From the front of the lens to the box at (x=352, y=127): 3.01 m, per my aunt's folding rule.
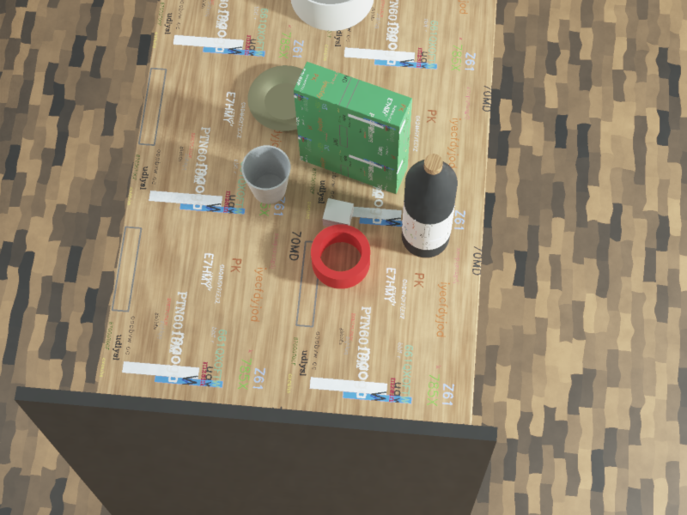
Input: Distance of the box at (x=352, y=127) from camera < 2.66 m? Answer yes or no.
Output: no
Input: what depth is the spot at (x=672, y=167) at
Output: approx. 4.35 m
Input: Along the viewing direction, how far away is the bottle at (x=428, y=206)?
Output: approx. 2.91 m
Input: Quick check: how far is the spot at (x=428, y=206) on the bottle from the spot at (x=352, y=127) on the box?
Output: approx. 0.25 m
